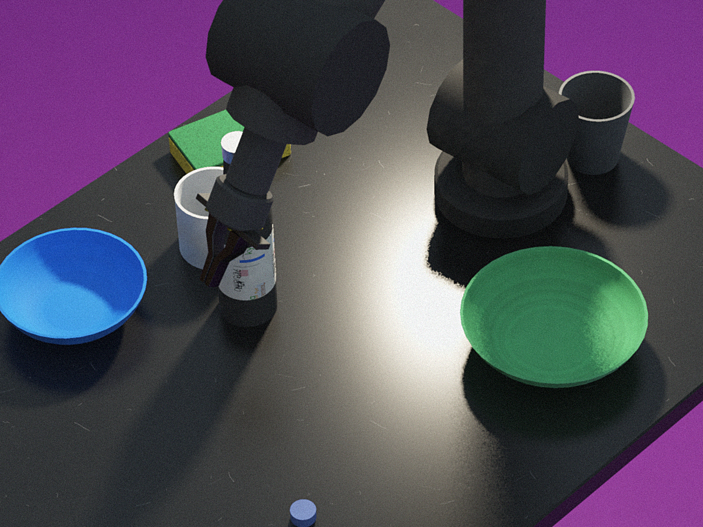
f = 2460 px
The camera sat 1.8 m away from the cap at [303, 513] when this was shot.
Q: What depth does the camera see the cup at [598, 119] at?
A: 2 m
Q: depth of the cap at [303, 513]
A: 1.8 m
